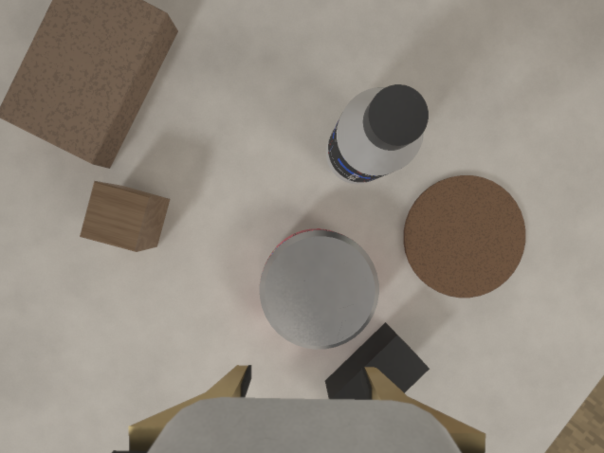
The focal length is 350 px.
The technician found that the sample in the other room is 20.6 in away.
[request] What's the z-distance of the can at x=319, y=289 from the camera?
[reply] 9.5 in.
